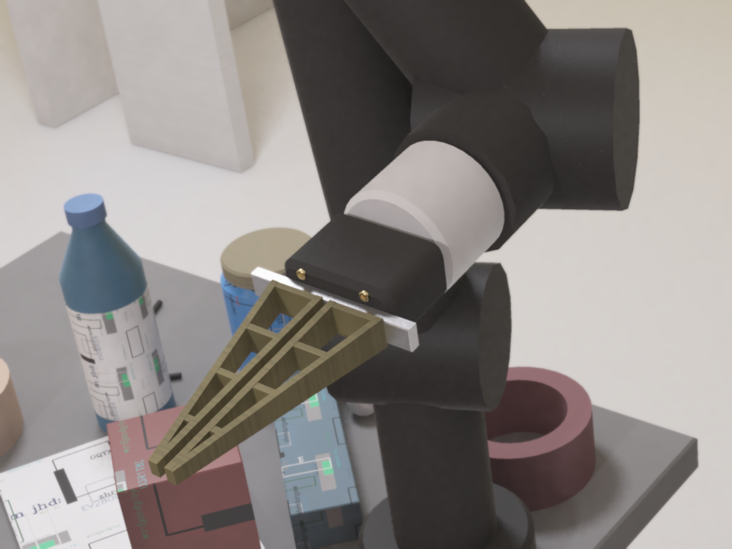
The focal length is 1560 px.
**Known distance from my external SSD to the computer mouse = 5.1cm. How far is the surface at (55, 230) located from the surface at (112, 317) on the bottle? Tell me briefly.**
That's roughly 182.4cm.

